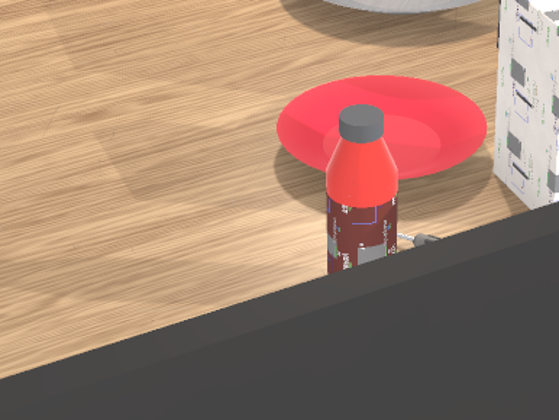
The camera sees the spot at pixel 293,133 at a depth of 1355 millimeters.
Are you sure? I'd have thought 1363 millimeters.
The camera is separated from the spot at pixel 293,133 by 1355 millimeters.
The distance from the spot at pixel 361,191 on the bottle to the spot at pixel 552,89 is 177 millimeters.
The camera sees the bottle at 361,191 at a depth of 1125 millimeters.
